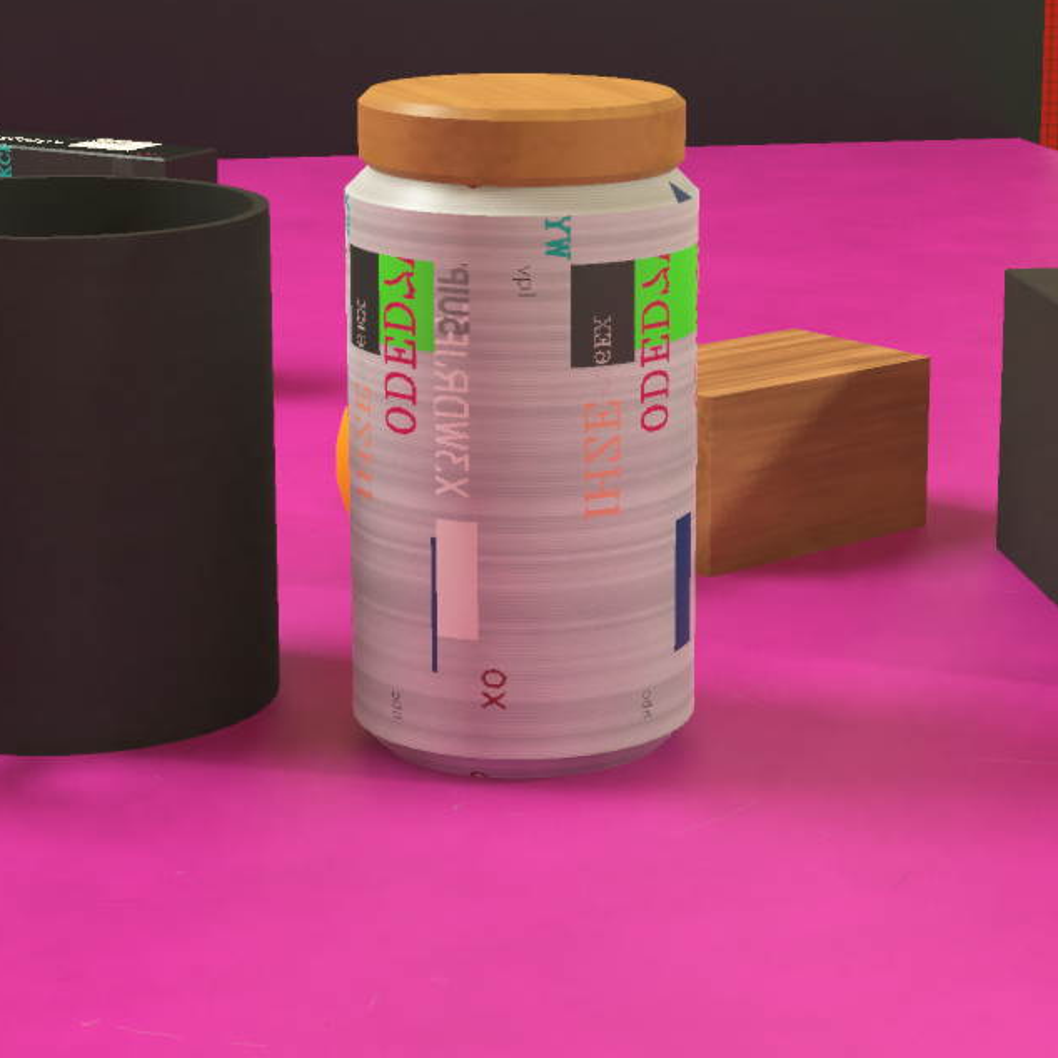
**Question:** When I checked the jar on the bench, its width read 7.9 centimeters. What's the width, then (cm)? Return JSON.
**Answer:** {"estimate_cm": 7.9}

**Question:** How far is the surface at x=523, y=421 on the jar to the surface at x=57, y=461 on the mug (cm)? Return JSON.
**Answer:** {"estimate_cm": 11}

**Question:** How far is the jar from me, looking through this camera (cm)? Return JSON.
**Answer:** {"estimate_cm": 70.2}

